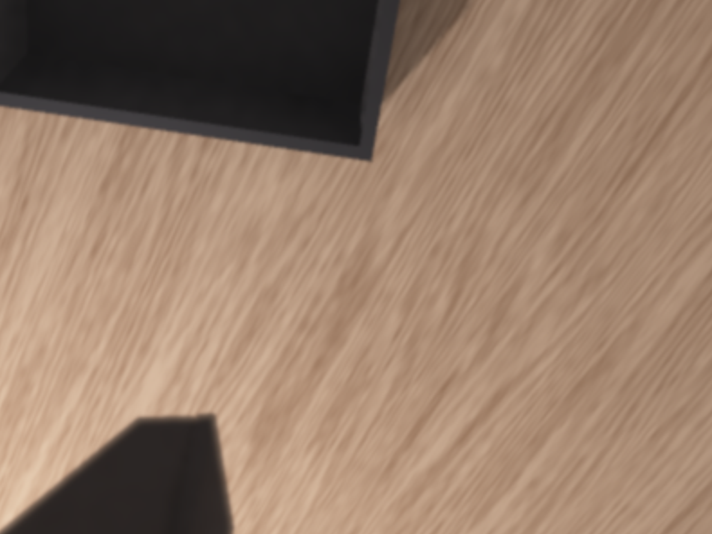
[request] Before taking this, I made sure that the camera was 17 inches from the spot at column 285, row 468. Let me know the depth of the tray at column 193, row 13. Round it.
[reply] 13 inches.
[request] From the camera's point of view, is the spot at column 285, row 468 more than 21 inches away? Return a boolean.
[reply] False
